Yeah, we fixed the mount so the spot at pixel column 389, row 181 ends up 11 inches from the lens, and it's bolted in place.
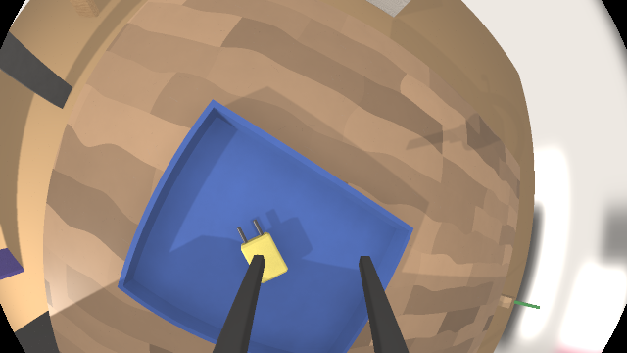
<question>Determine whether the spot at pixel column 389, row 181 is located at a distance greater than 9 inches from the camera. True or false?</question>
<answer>True.</answer>
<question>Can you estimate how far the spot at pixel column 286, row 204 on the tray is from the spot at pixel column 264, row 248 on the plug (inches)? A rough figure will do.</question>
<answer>2</answer>
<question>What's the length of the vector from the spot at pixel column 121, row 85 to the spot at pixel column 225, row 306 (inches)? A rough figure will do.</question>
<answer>12</answer>
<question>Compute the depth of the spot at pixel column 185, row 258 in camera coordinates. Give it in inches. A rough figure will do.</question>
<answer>7</answer>
